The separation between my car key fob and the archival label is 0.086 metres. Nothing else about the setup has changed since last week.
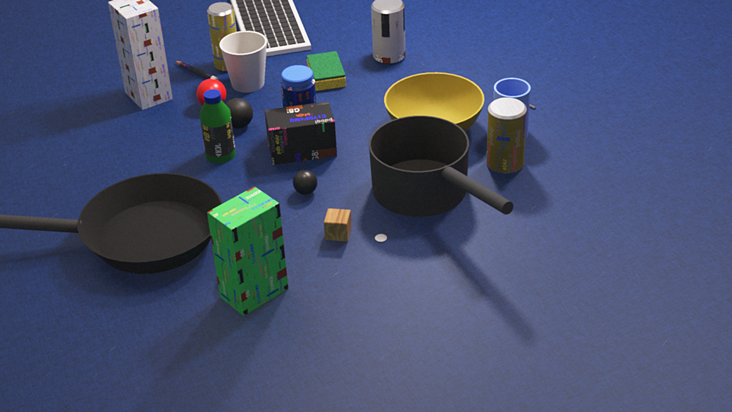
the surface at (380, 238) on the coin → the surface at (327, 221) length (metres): 0.09
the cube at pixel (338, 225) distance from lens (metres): 1.96
